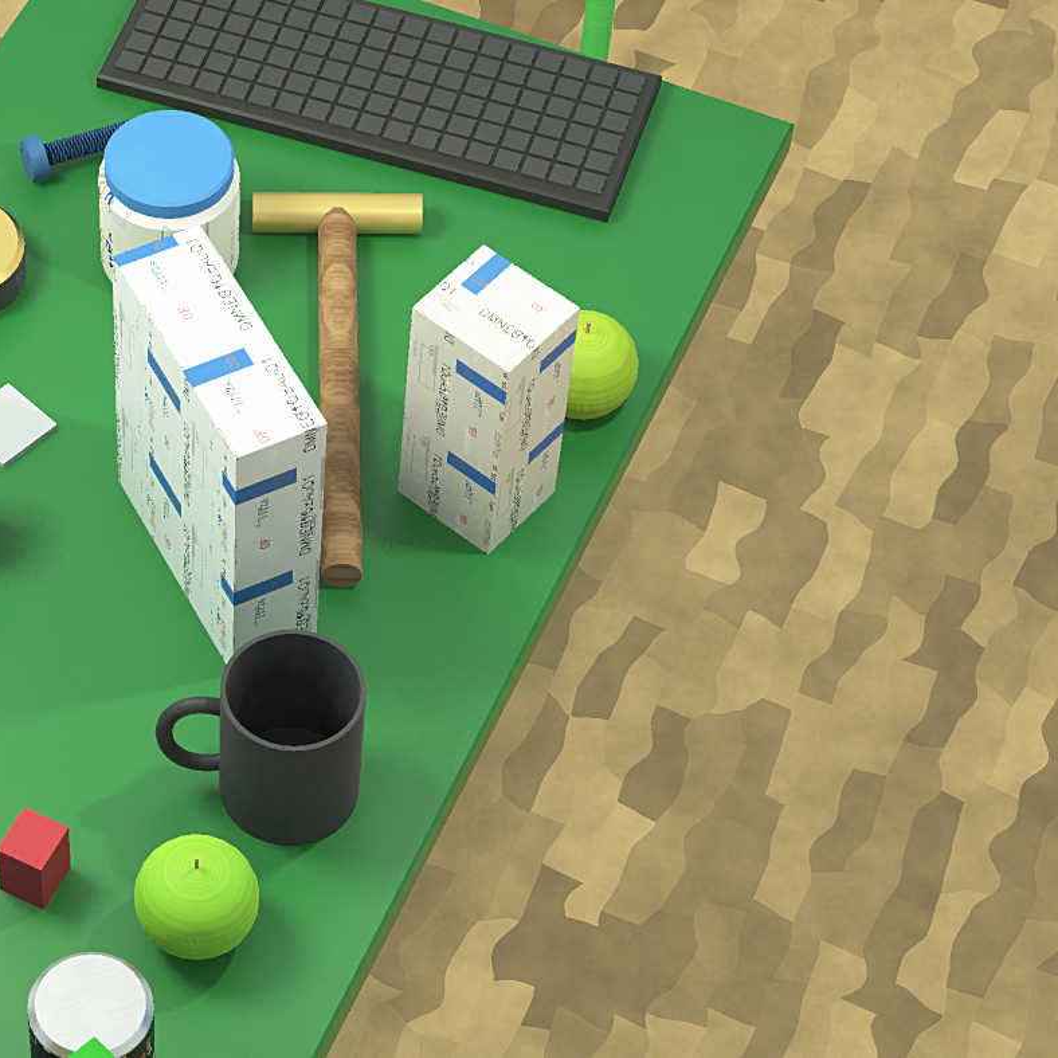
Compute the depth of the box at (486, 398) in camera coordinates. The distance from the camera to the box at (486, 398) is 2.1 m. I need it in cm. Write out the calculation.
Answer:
Depth ~ 210.0 cm (your figure)
There's nothing to calculate: the depth is 210.0 cm.
